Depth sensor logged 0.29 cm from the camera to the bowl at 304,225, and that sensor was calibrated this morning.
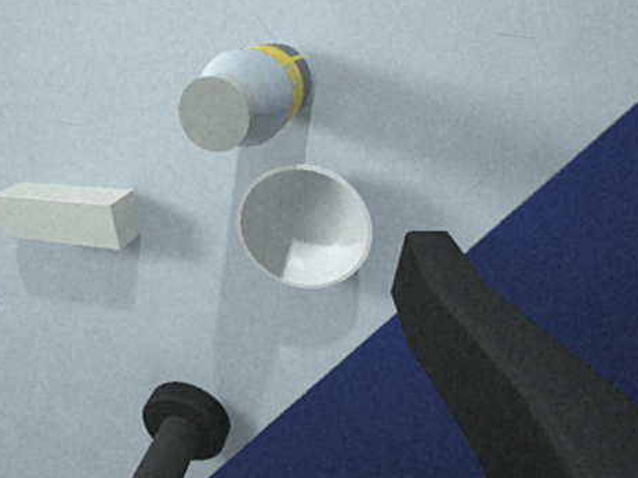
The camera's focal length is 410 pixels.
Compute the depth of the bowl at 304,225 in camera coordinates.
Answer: It looks closer to 0.295 m, so I'd double-check that 0.29 cm.
